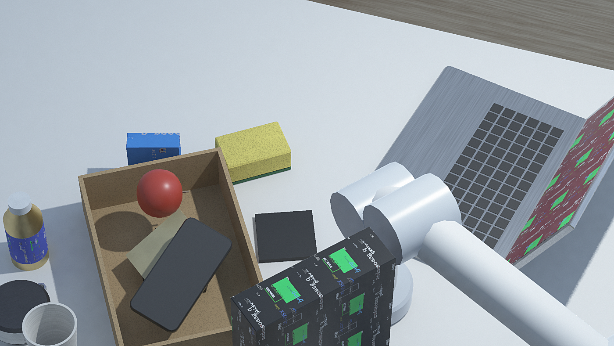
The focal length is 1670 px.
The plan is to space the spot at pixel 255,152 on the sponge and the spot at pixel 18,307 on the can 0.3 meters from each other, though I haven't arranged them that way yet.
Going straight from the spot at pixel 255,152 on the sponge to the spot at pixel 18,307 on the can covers 0.4 meters.
